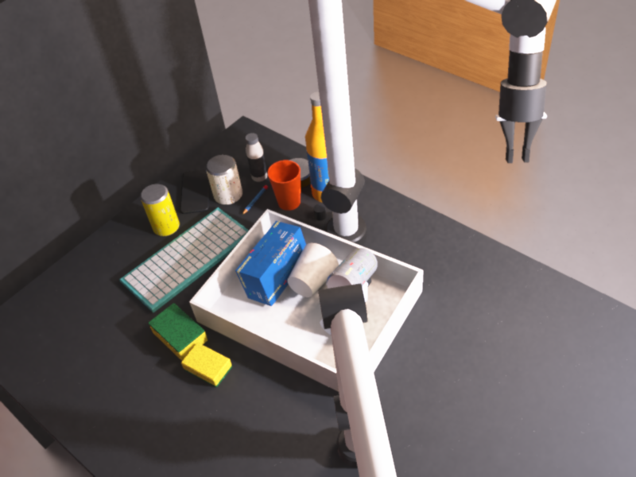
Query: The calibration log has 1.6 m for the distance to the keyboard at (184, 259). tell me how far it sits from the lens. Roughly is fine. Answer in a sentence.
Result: I'll go with the given 1.6 m.
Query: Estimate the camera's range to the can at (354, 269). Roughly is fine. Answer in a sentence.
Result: The depth is 1.4 m.
